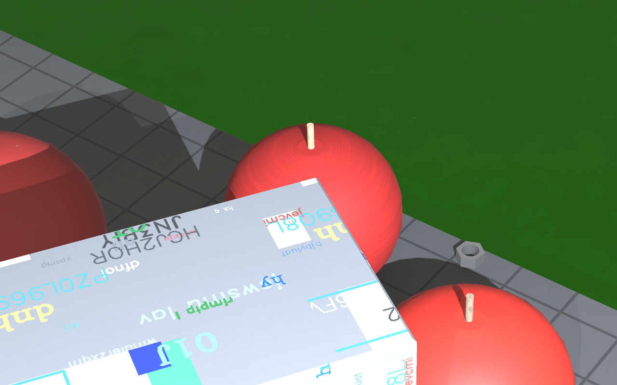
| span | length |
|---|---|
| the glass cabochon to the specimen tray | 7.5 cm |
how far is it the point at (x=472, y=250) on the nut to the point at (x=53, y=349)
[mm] 290 mm
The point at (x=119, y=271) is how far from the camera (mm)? 414 mm
